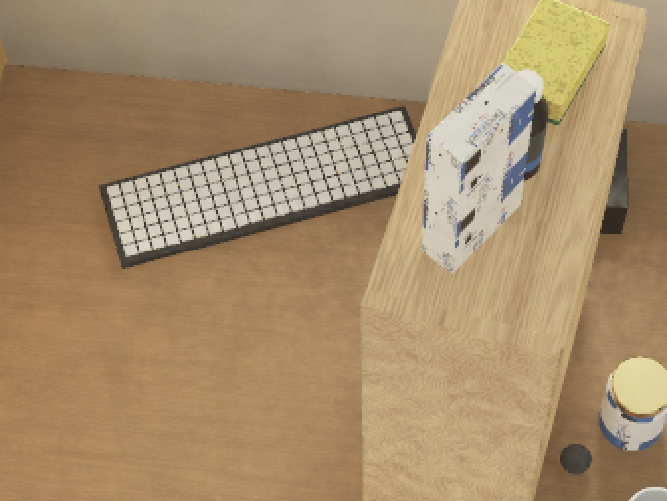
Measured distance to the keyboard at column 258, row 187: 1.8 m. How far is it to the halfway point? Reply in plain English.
Going by the figure you gave, it's 0.9 m.
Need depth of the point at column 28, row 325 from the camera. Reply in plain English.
The distance between the lens and the point at column 28, row 325 is 1.74 m.
